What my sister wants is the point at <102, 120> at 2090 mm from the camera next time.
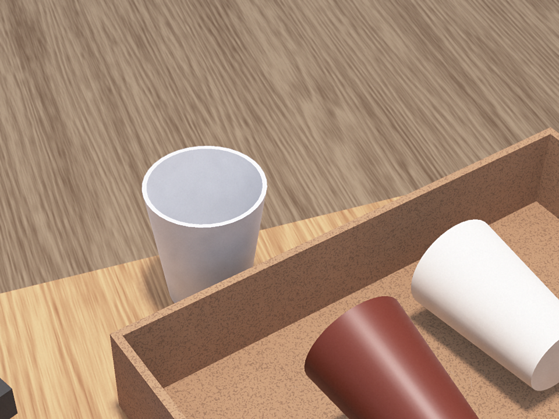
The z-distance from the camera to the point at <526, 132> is 2301 mm.
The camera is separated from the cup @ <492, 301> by 799 mm.
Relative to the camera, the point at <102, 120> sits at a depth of 2315 mm.
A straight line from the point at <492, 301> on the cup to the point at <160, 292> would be 258 mm long.
